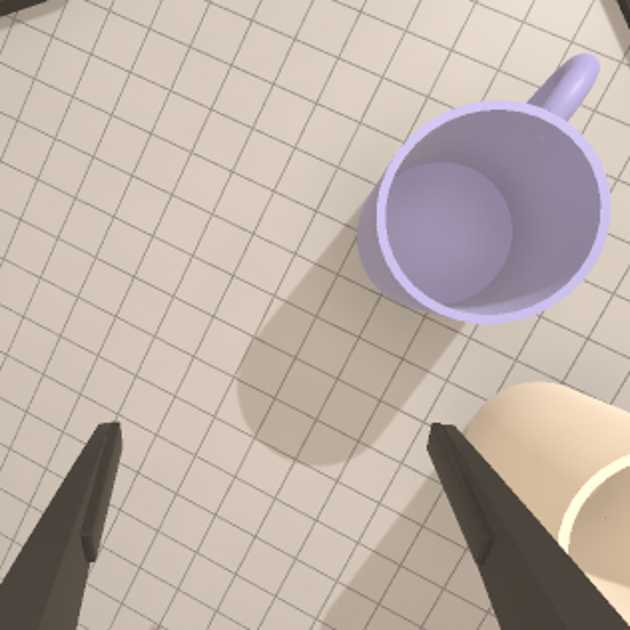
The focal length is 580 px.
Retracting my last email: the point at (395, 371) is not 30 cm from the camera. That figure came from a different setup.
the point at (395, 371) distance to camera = 29 cm
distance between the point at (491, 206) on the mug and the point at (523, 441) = 11 cm
